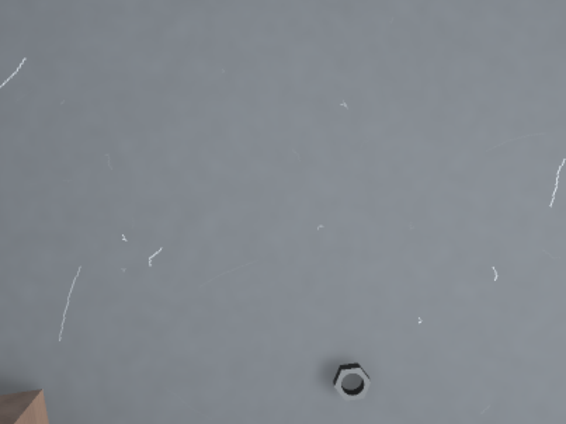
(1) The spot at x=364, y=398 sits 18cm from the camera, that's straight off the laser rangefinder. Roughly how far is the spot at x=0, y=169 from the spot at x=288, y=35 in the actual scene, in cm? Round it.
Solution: About 7cm
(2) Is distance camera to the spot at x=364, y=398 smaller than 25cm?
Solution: Yes
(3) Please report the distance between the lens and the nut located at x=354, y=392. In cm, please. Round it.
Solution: About 18cm
